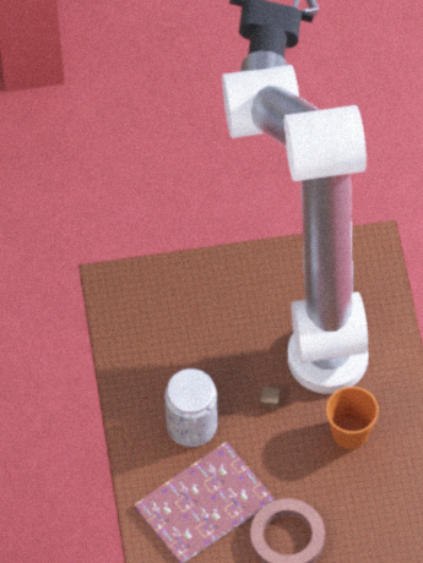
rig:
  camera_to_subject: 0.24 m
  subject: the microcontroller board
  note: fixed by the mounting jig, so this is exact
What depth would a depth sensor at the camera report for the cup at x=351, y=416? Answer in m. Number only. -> 4.68
